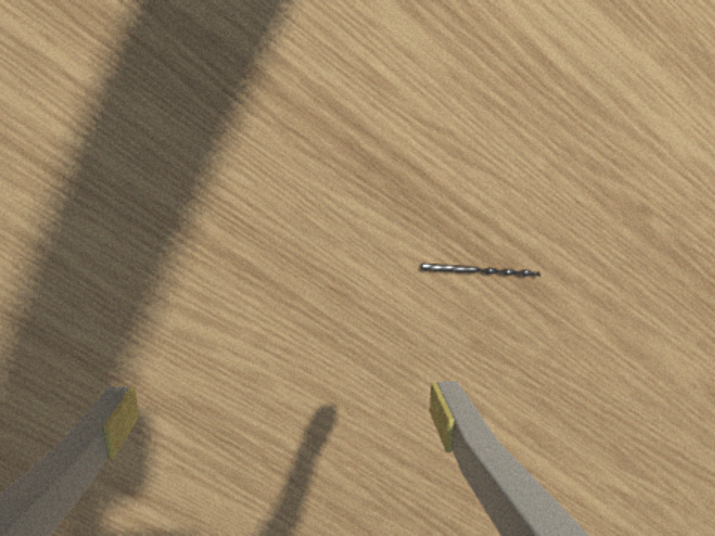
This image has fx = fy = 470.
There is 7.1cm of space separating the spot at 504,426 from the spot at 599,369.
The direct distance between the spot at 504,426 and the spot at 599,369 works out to 7.1cm.
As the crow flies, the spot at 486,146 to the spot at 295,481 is 24.8cm.
